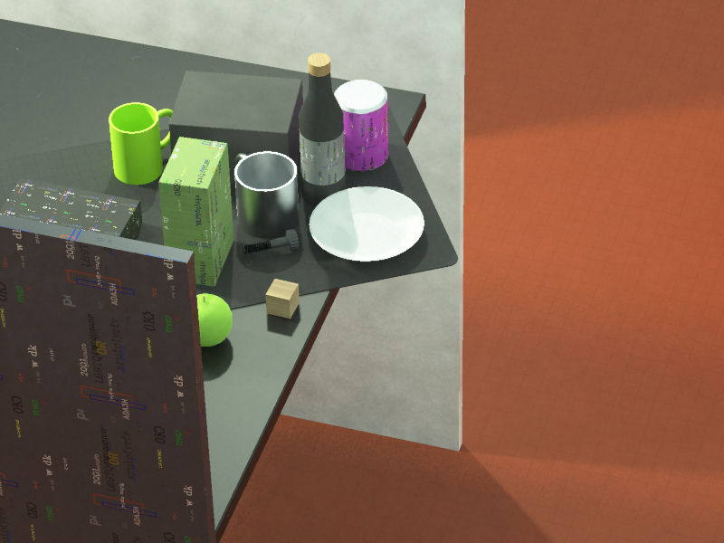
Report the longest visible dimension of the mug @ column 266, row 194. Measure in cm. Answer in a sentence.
The span of the mug @ column 266, row 194 along its longest direction is 12 cm.
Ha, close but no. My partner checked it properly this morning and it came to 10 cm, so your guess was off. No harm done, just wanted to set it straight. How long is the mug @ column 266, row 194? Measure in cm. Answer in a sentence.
The longest visible dimension of the mug @ column 266, row 194 is 10 cm.
